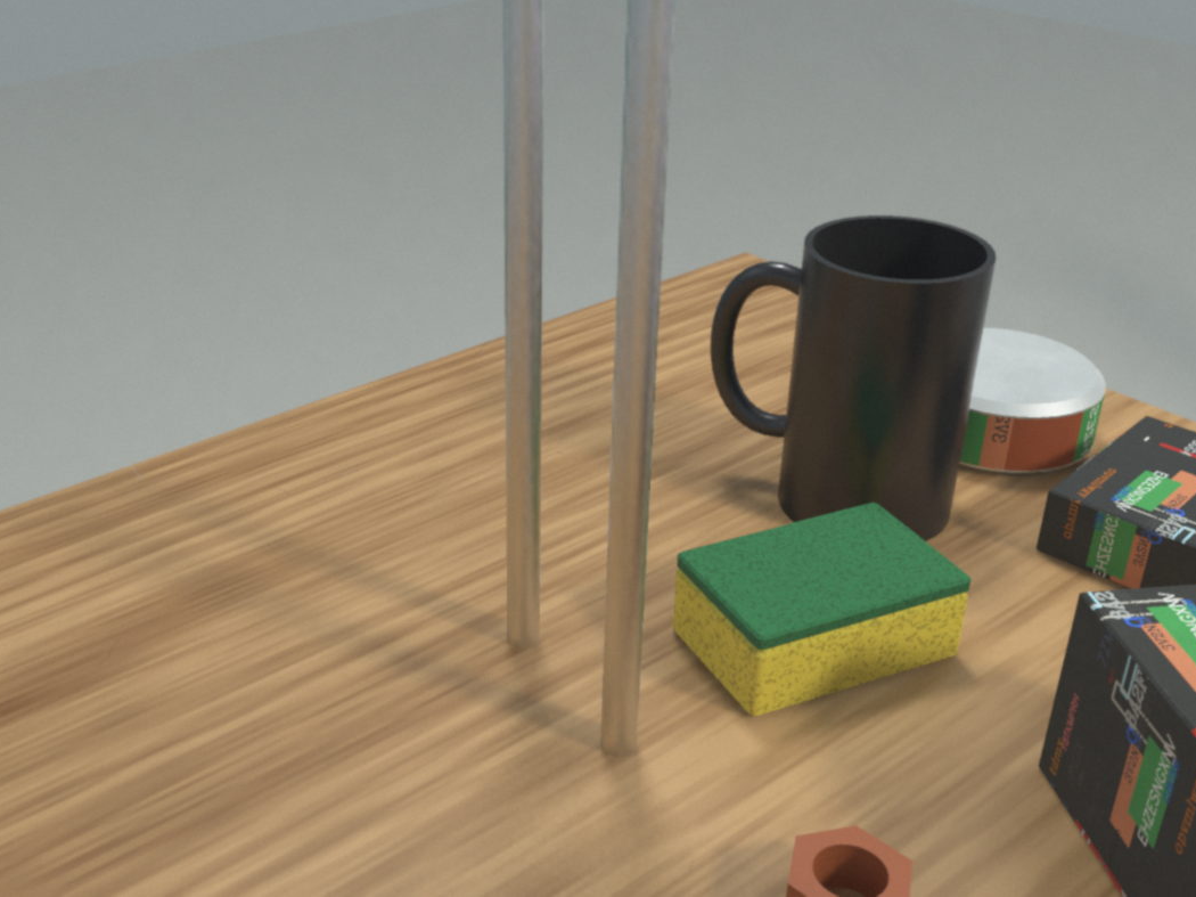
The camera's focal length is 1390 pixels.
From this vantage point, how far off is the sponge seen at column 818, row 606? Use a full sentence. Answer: The range from the camera to the sponge seen at column 818, row 606 is 46.4cm.
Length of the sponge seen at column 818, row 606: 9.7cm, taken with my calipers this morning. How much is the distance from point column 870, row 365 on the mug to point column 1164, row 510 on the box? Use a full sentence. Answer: Point column 870, row 365 on the mug and point column 1164, row 510 on the box are 12.4cm apart.
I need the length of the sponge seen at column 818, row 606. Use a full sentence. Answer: The longest visible dimension of the sponge seen at column 818, row 606 is 9.7cm.
